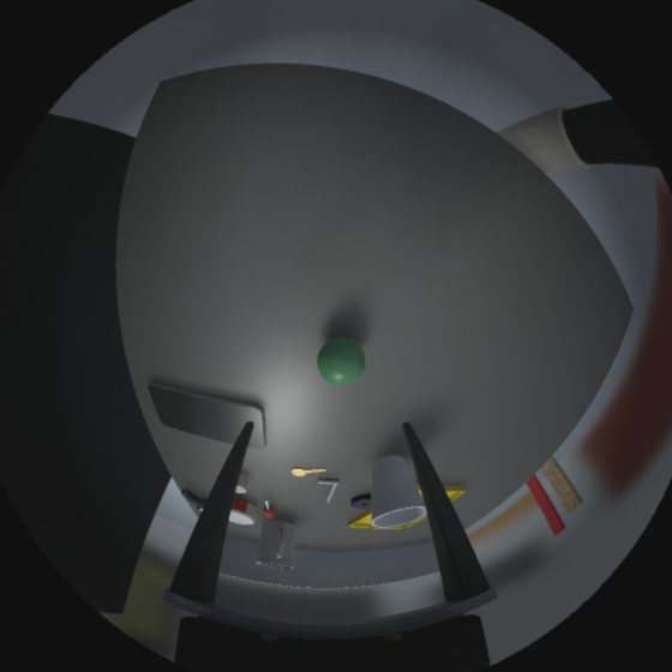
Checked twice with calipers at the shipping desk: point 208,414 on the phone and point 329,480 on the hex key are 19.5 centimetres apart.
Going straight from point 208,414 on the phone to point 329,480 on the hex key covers 19.5 centimetres.
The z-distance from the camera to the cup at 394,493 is 21.2 centimetres.
